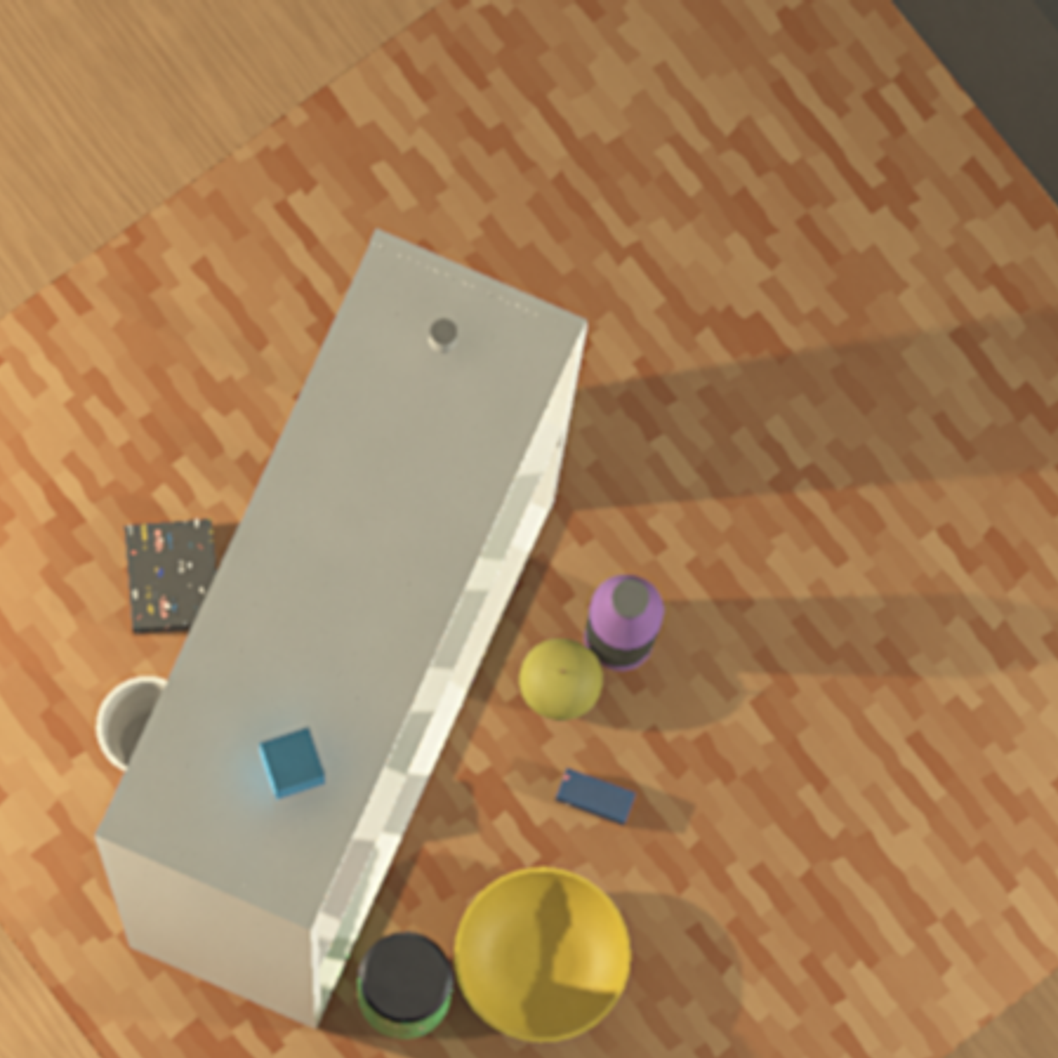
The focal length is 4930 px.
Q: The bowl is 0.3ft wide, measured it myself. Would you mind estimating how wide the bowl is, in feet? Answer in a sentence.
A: The physical width of the bowl comes out to 0.3ft.
